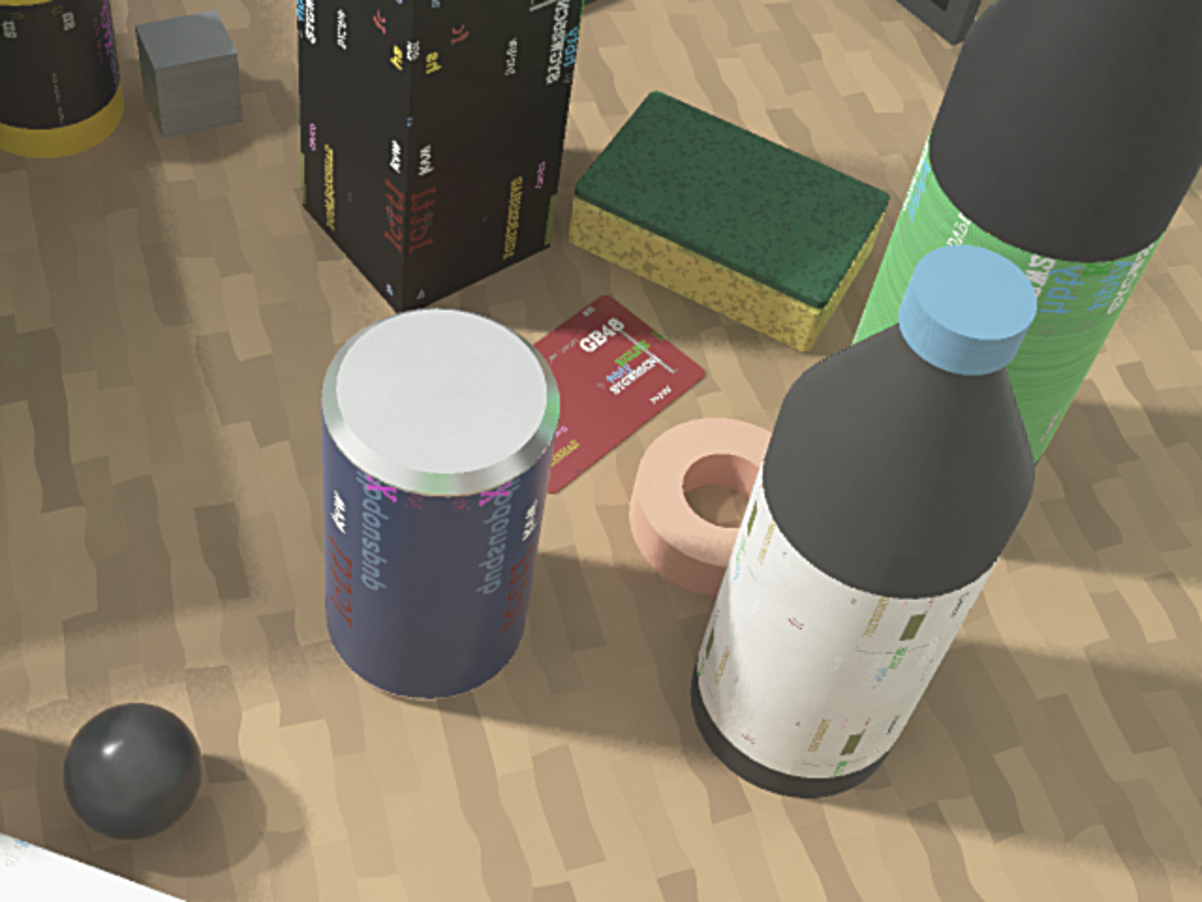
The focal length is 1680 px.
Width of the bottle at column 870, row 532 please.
6.7 centimeters
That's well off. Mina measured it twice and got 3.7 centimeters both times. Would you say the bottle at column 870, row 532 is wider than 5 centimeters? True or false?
false
